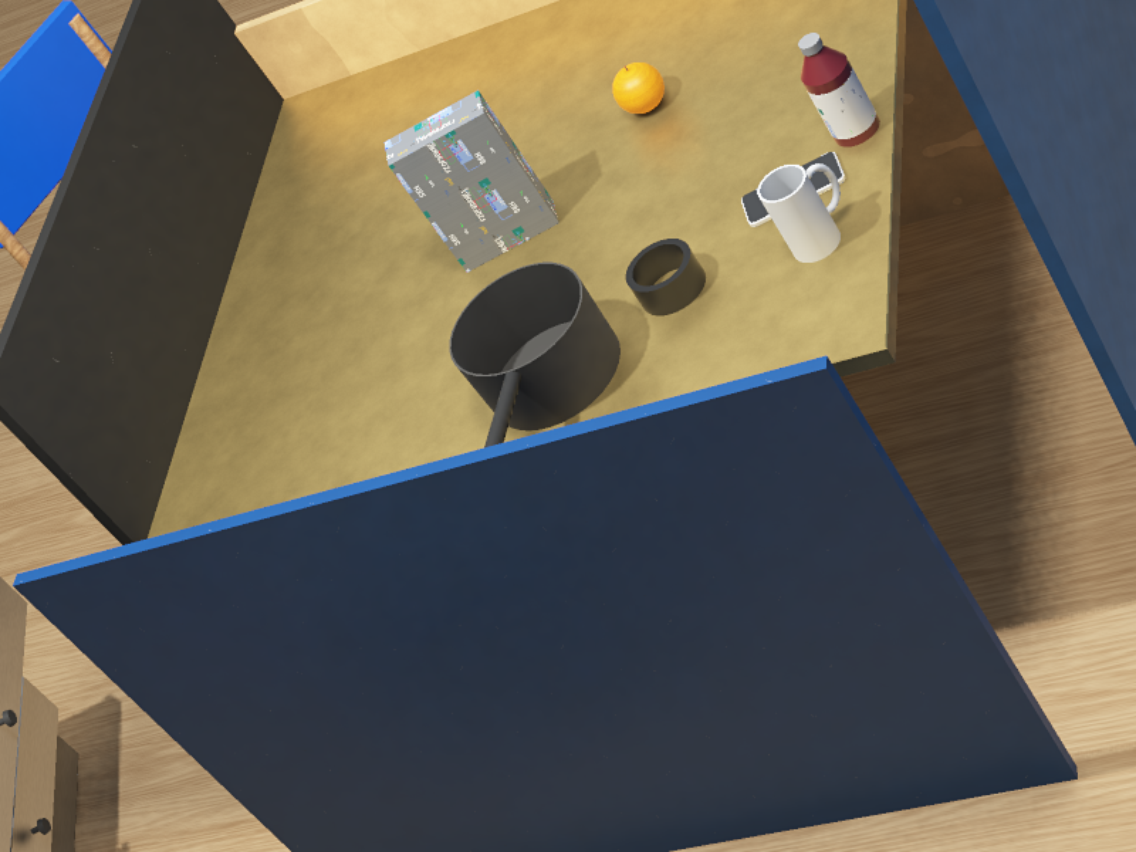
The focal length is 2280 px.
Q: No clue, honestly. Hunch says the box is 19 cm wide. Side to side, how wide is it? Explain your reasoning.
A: Depth ≈ 323.3 cm
Opposite edges: (425, 214), (519, 150)
Size in the image = sqrt((519 - 425)^2 + (214 - 150)^2) = 114 px
Physical size = depth * size in the image / focal length = 323.3 * 114 / 2280 = 16.2 cm
